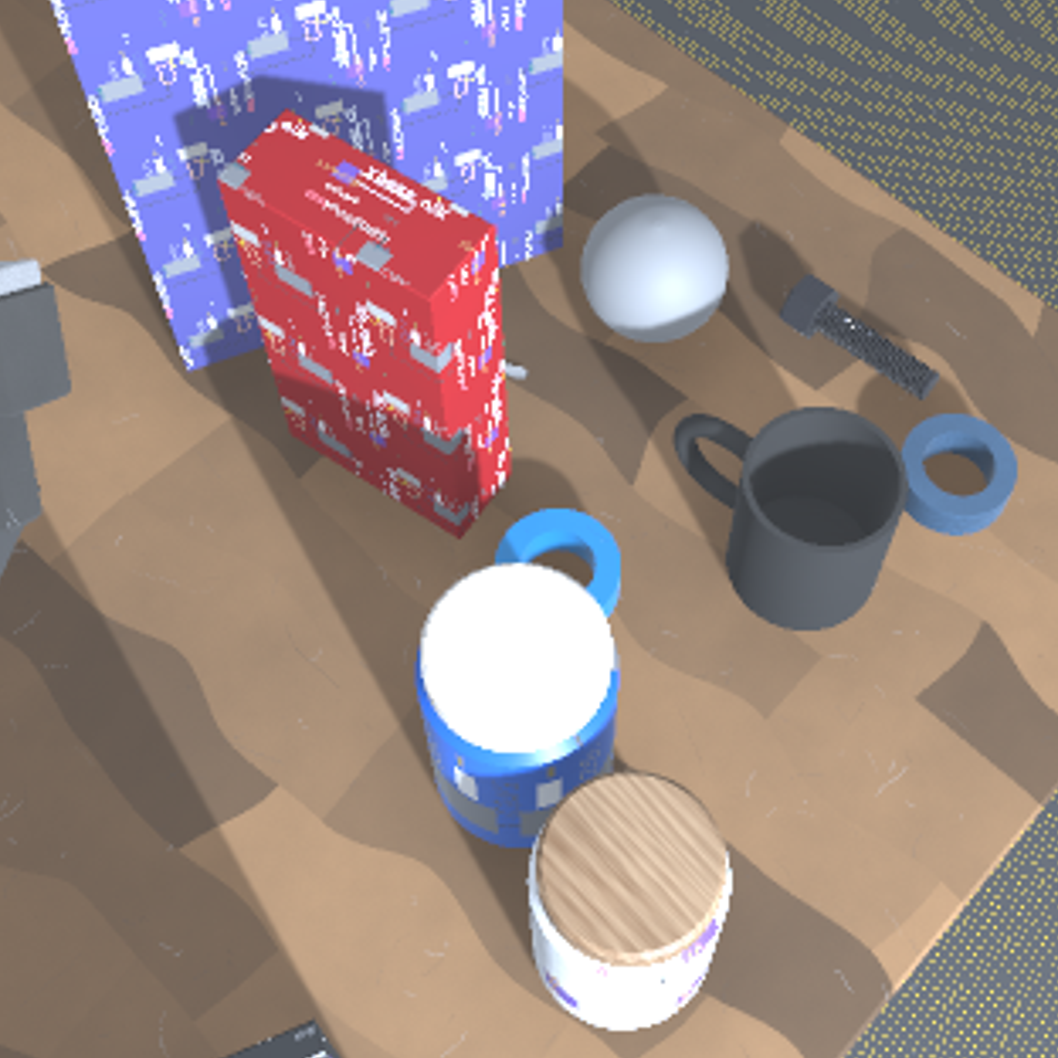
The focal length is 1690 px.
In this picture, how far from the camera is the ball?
Roughly 29 inches.
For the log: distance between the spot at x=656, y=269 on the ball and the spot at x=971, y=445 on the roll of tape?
Roughly 6.4 inches.
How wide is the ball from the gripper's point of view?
Roughly 2.5 inches.
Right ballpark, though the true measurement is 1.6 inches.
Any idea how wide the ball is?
1.6 inches.
